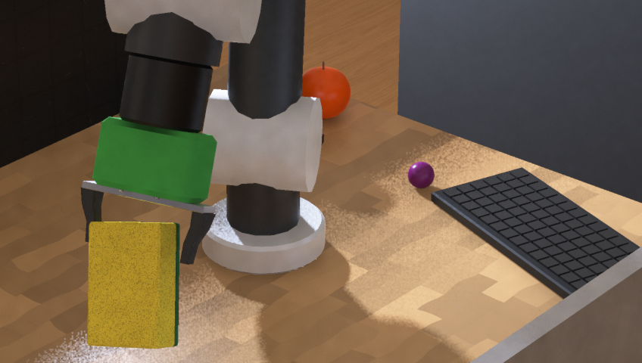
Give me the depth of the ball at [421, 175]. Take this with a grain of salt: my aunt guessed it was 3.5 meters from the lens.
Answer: 2.5 meters.
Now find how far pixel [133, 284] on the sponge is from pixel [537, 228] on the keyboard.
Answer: 0.7 meters.
